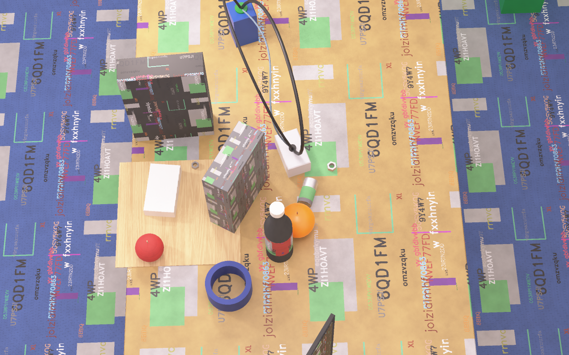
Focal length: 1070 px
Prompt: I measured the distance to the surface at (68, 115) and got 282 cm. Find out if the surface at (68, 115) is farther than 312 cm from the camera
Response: No.

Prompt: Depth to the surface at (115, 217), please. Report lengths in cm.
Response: 269

